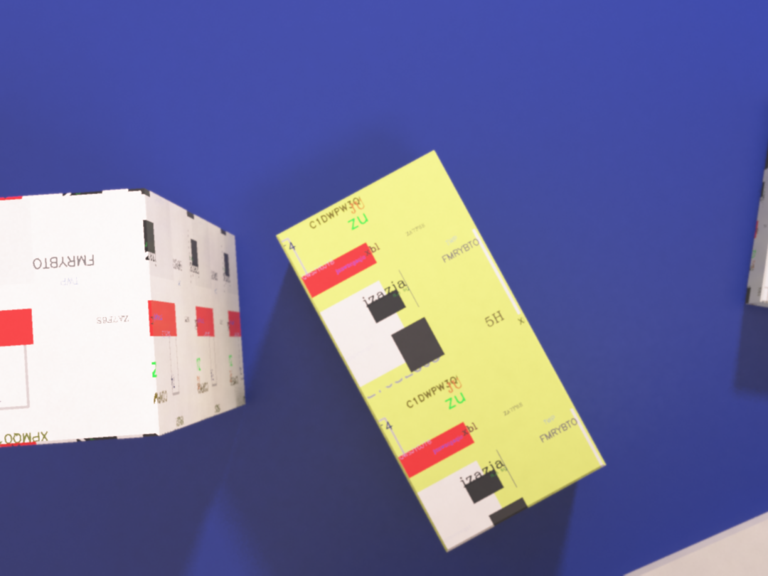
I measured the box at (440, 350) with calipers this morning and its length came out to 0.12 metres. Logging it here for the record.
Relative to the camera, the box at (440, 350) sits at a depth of 0.534 metres.
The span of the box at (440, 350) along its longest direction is 0.12 metres.
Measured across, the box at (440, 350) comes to 0.06 metres.
